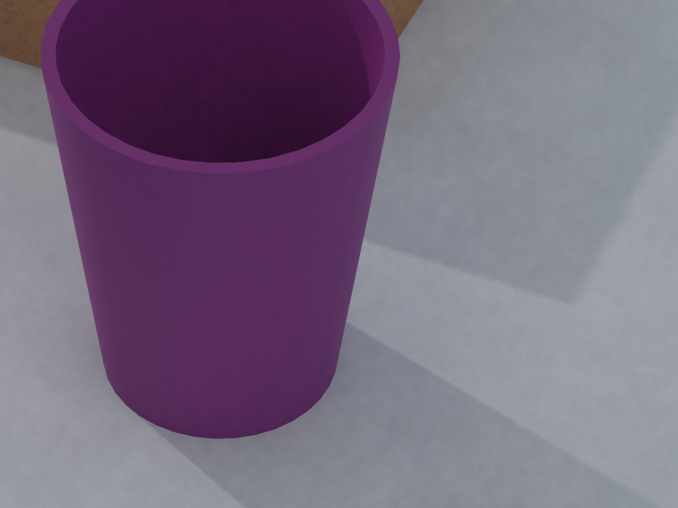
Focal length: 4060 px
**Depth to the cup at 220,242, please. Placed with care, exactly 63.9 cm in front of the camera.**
63.9 cm

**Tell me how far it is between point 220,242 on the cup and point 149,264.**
about 1.5 cm

